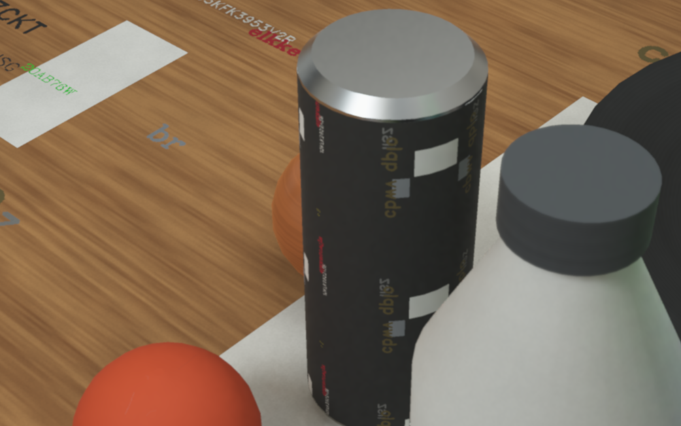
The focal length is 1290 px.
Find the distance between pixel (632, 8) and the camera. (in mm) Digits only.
634

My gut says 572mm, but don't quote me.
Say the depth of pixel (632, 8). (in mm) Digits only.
634

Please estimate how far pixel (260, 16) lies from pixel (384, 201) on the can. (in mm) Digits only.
294

